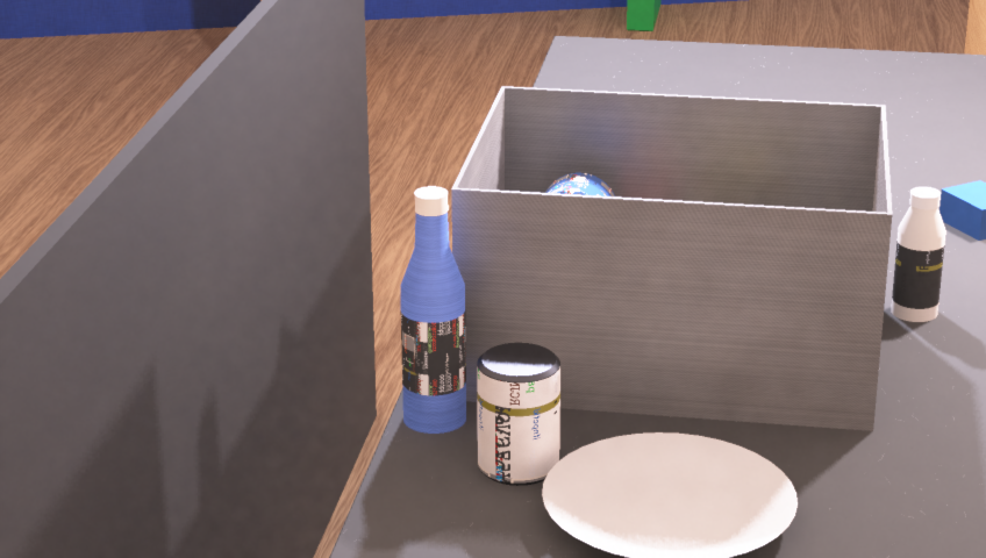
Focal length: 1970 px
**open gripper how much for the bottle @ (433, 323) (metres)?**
0.06 metres

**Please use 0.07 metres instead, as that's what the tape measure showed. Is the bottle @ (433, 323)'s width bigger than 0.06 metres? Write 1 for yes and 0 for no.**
1

